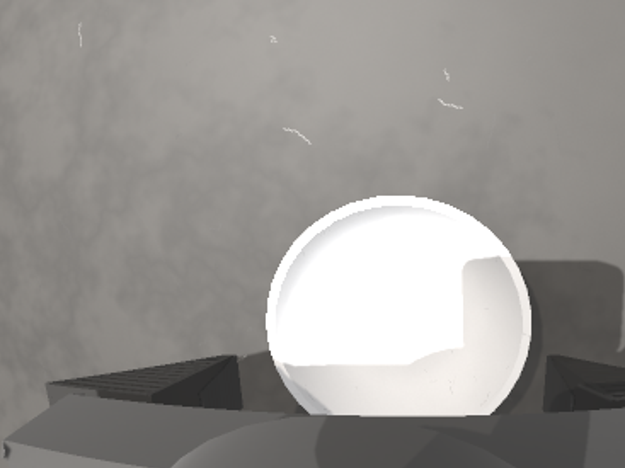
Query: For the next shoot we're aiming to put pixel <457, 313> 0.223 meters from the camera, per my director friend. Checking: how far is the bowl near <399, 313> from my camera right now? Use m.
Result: 0.183
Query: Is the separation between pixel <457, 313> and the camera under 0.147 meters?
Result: no
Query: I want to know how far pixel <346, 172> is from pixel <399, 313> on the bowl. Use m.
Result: 0.053
